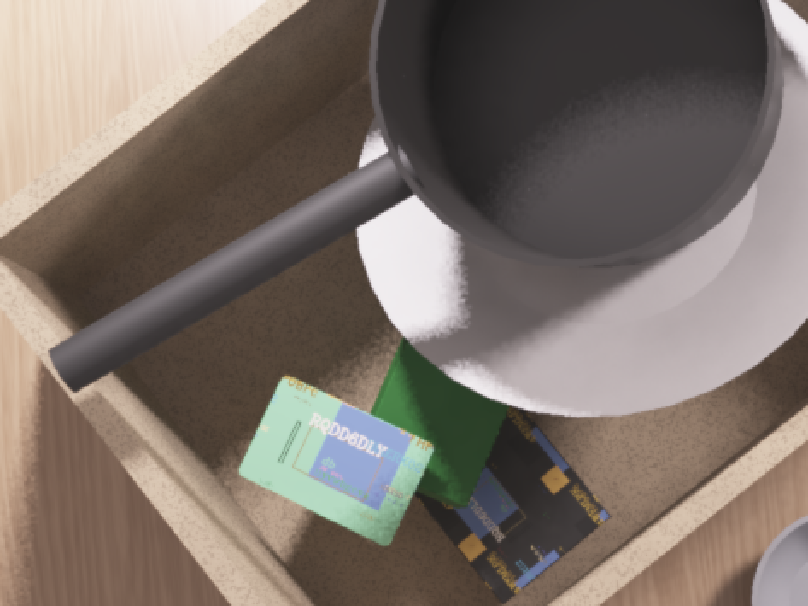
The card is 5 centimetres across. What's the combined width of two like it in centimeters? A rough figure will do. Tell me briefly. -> That would be 10 centimetres.
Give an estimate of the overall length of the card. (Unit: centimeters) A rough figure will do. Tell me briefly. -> It's 8 centimetres long.
